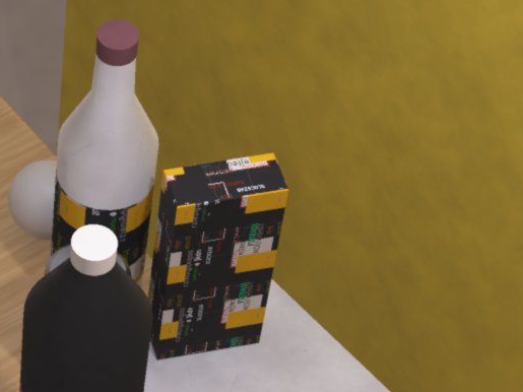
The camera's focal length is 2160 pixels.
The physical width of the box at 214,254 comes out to 0.09 meters.
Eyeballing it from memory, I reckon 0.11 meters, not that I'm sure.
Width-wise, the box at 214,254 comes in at 0.09 meters.
